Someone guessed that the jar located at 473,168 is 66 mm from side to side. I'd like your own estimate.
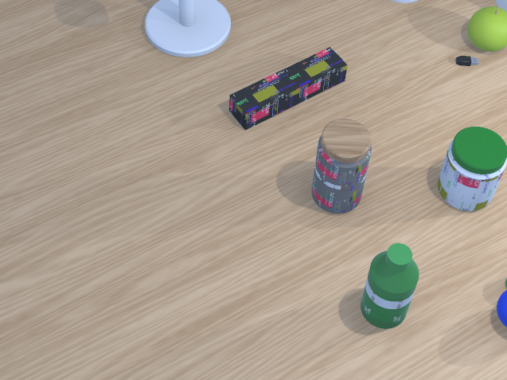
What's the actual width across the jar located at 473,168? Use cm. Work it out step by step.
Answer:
Depth ≈ 123.1 cm
Edge pixels: (445, 159), (501, 178)
Span in the image = √((501 - 445)² + (178 - 159)²) = 59 px
Focal length ≈ 910 px
True span = depth × span in the image / focal length = 123.1 × 59 / 910 = 8.0 cm
